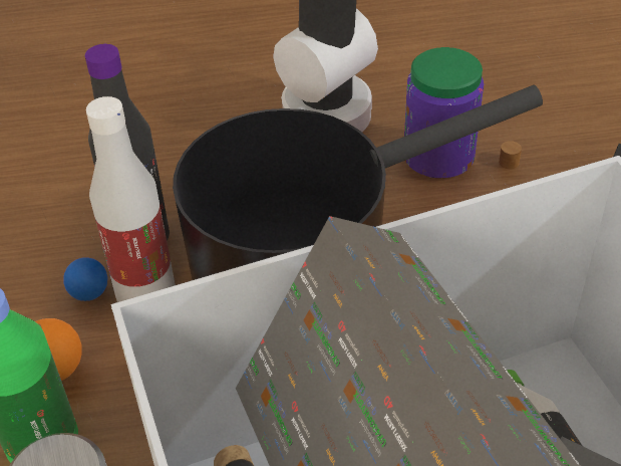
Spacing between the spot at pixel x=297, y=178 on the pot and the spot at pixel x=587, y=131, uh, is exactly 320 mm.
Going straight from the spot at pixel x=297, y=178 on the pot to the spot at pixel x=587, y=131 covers 320 mm.
